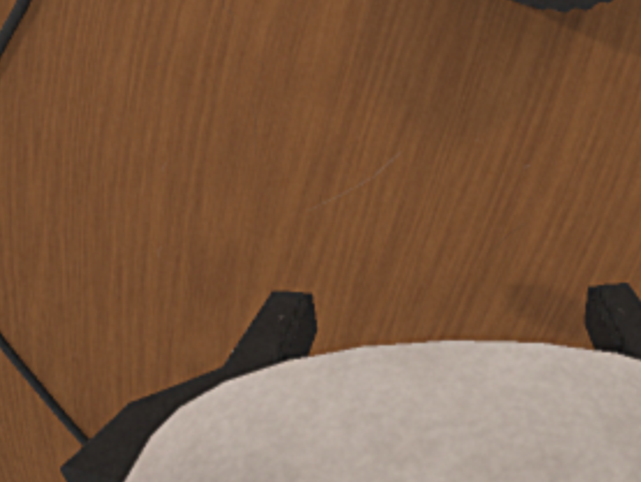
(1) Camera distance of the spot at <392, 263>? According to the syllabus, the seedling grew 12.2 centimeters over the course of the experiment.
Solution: Around 18.6 centimeters.
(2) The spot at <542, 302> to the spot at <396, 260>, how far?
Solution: Around 5.2 centimeters.
